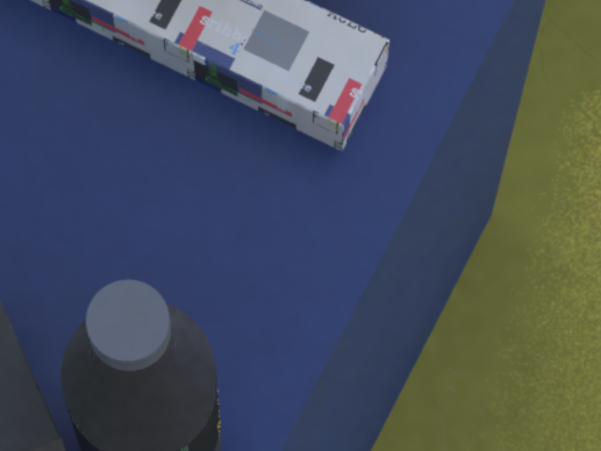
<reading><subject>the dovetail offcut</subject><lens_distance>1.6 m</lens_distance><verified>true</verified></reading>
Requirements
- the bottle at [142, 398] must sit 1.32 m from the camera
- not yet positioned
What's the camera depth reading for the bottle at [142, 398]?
1.22 m
